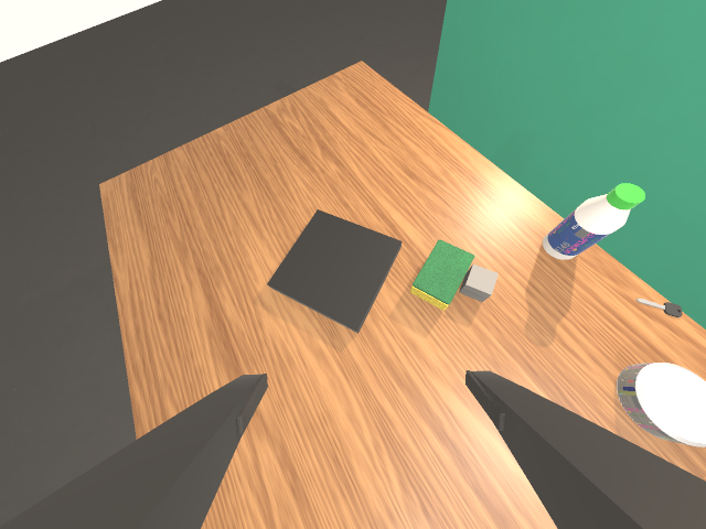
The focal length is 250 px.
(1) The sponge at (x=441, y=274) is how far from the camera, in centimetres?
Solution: 37 cm from the camera.
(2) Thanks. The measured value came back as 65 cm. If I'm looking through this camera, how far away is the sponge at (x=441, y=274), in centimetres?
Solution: That's 65 cm.
